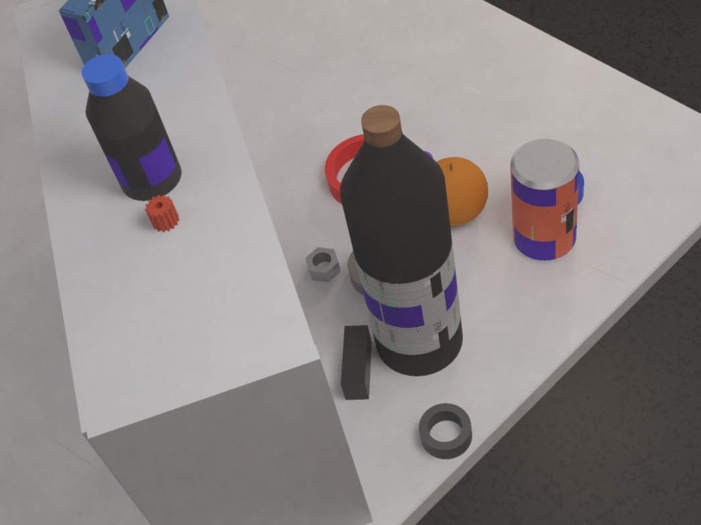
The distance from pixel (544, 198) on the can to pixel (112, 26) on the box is 42.5 cm.
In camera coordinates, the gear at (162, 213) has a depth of 78.6 cm.
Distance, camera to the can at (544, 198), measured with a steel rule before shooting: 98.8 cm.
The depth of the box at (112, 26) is 89.2 cm.
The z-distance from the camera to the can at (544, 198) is 98.8 cm.
